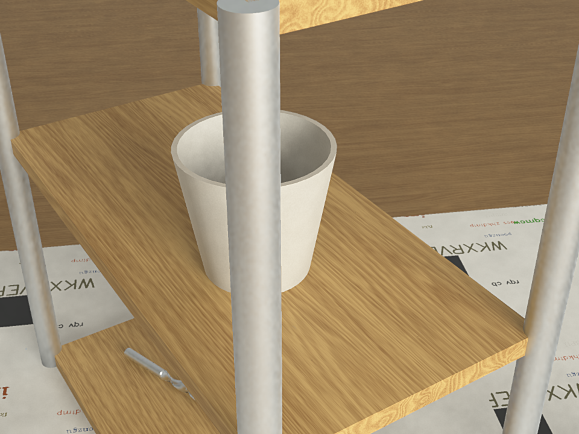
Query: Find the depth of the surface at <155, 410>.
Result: 68.2 centimeters
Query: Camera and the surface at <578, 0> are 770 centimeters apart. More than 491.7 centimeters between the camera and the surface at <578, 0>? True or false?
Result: true
